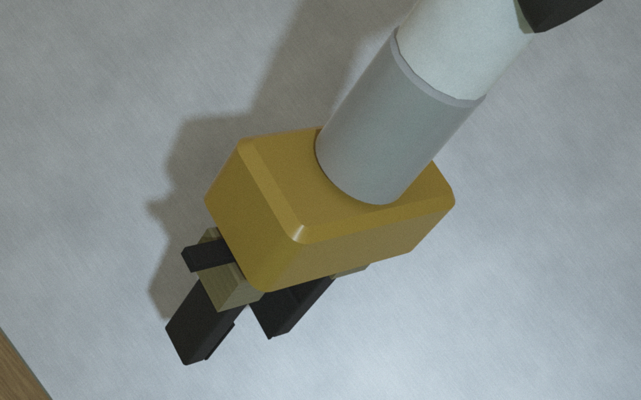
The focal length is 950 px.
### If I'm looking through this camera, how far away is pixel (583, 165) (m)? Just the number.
0.631

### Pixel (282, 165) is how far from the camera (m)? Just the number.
0.382

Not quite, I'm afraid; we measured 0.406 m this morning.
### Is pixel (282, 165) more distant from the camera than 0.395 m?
yes

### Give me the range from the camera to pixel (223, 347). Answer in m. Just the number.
0.639

